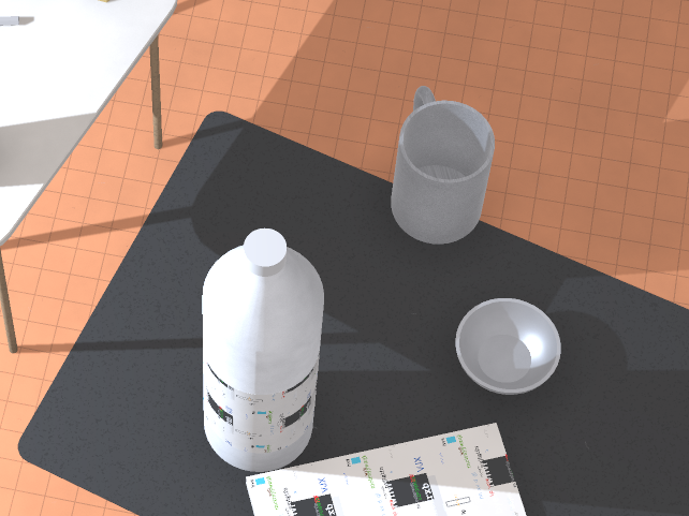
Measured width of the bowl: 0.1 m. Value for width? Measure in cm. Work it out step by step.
Real size = 10.0 cm (given)
So the width is 10.0 cm.
